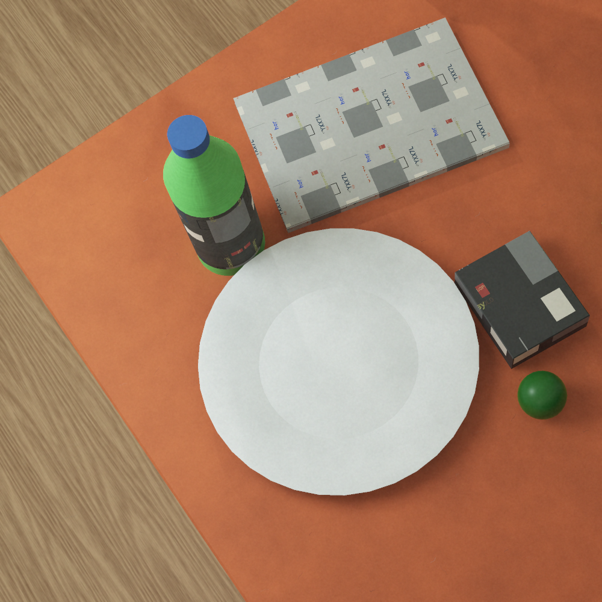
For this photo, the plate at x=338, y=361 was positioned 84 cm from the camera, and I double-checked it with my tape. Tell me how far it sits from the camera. 84 cm
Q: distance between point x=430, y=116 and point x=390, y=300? ~15.1 cm
